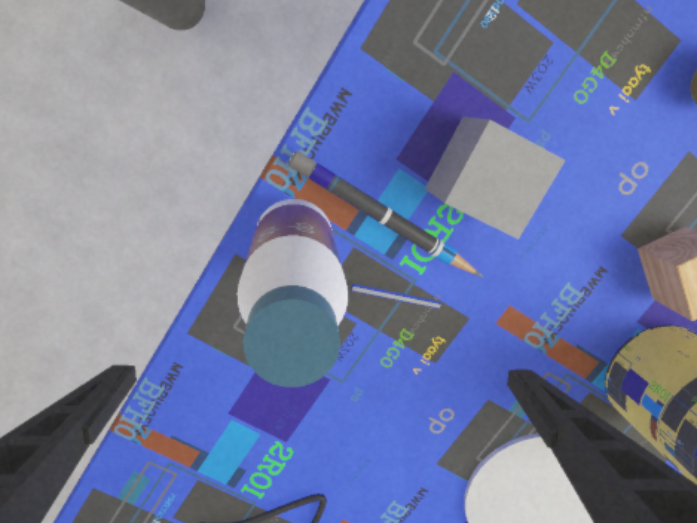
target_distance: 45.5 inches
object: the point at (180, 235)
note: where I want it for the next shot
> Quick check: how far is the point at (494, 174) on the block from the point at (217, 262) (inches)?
6
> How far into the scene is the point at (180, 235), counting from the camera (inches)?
41.2
